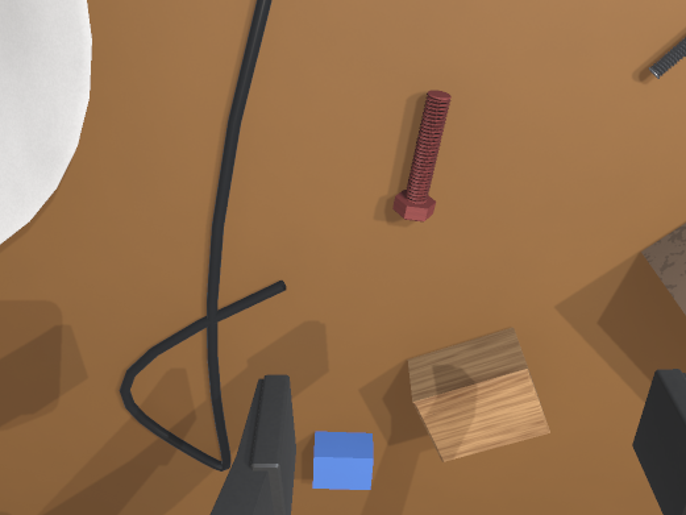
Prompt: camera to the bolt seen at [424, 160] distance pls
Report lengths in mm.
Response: 218mm

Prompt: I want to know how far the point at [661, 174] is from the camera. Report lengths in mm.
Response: 230mm

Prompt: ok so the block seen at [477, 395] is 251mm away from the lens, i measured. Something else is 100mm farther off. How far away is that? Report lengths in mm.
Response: 351mm

